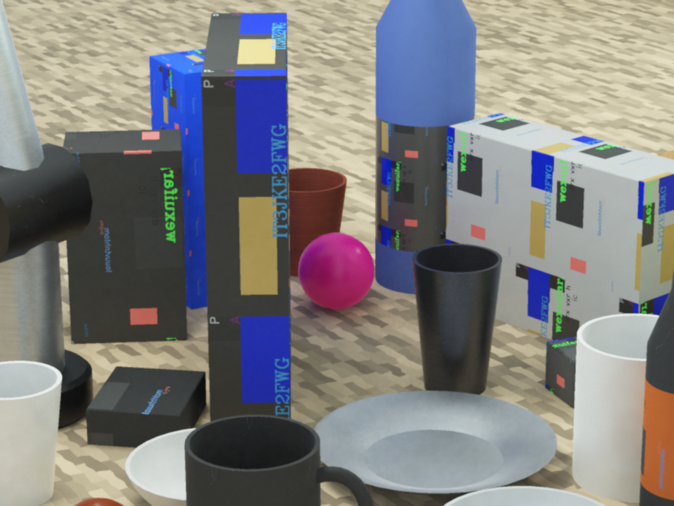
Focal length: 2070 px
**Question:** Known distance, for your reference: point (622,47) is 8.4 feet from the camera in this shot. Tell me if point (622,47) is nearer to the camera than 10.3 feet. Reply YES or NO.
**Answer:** YES.

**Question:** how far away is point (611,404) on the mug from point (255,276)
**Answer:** Roughly 0.9 feet.

